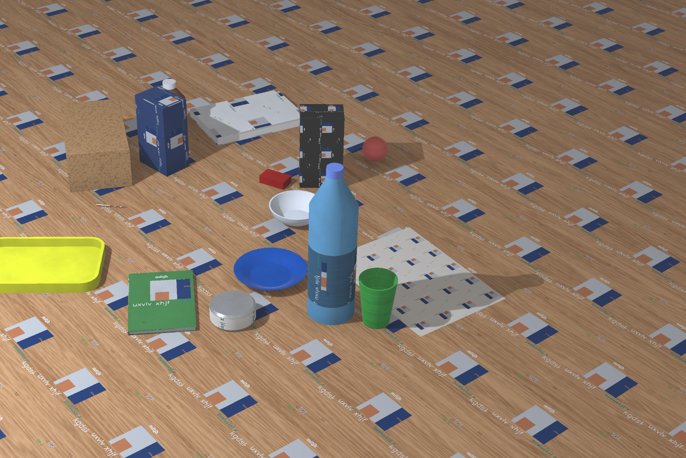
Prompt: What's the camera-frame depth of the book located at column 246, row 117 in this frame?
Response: approx. 2.78 m

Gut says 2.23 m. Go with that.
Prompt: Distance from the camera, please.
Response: approx. 2.78 m

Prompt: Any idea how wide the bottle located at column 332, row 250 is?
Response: approx. 0.09 m

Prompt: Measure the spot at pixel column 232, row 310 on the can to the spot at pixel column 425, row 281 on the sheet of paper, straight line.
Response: approx. 0.39 m

